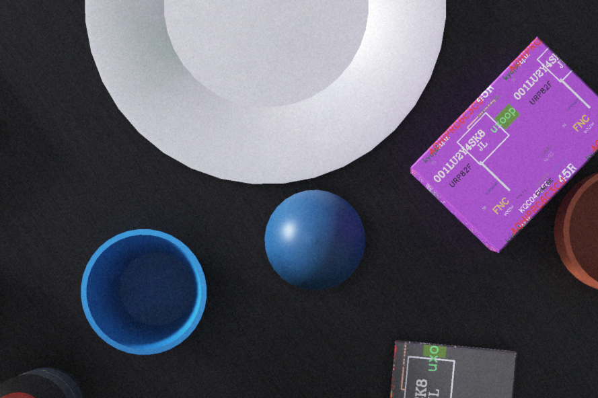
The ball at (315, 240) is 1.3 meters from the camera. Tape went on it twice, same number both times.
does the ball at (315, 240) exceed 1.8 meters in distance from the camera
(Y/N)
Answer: N.
